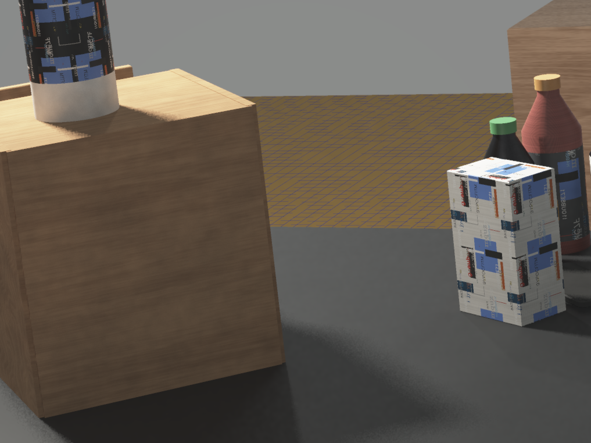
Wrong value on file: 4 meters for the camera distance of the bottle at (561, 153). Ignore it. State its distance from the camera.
2.73 meters

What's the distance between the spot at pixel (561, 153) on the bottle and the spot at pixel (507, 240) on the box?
0.26 meters

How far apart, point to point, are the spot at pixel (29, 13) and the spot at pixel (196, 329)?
0.36 meters

